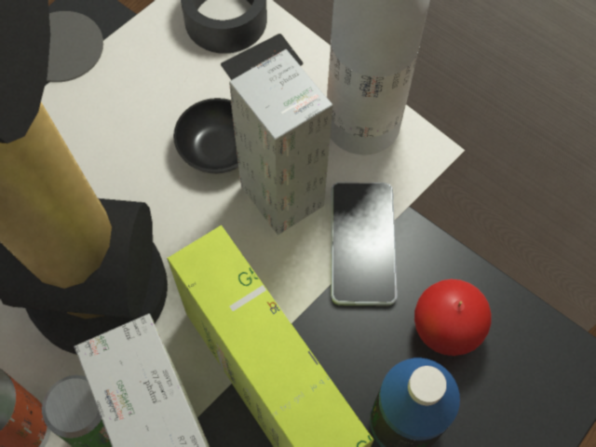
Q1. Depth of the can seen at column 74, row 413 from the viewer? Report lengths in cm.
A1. It's about 70.7 centimeters away.

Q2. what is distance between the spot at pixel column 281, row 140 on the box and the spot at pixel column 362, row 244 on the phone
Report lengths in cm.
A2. About 21 centimeters.

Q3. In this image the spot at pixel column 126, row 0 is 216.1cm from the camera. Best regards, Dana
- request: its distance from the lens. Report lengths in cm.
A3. The camera is 216.1 centimeters from the spot at pixel column 126, row 0.

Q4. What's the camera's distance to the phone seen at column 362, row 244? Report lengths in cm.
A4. That's 92 centimeters.

